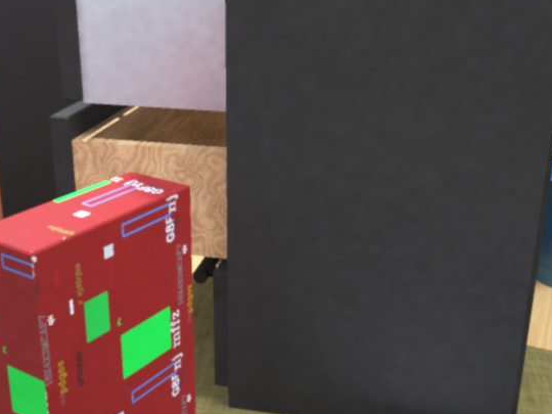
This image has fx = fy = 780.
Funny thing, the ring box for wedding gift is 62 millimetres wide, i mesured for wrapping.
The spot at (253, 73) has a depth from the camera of 413 millimetres.
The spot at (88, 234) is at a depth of 309 millimetres.
